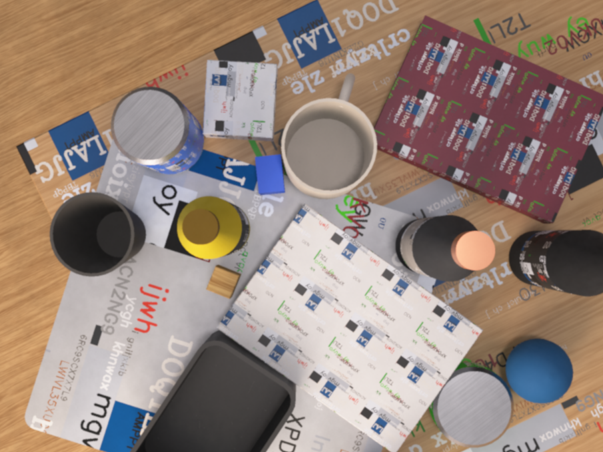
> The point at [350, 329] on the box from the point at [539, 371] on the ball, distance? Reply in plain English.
Roughly 0.193 meters in a straight line.
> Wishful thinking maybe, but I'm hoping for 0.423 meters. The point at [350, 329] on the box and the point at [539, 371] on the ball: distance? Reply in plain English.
About 0.193 meters apart.
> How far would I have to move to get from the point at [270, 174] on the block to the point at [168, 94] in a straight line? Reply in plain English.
It comes to 0.136 meters.
